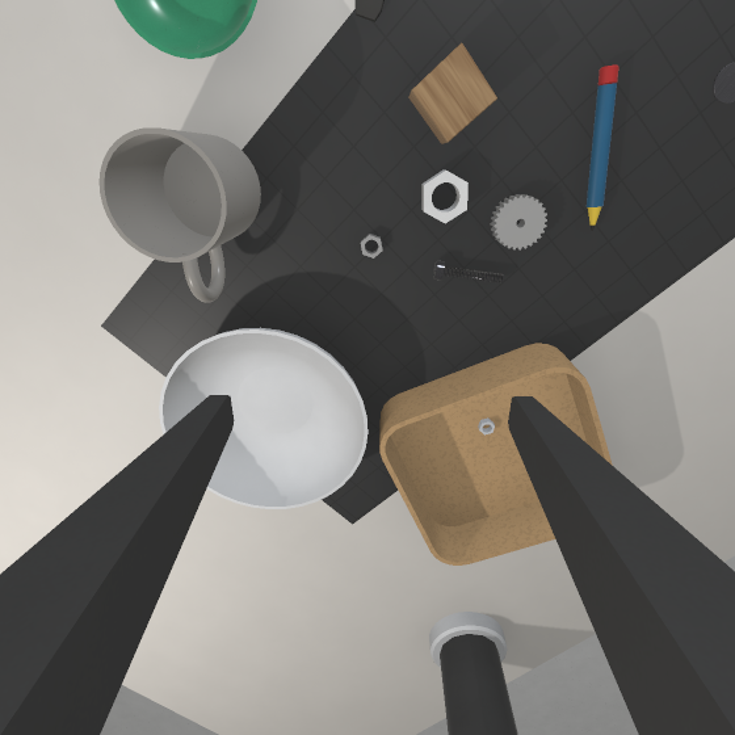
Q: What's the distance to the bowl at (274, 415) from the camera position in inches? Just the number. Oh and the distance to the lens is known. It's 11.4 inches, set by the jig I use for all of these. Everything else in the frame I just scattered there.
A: 11.4
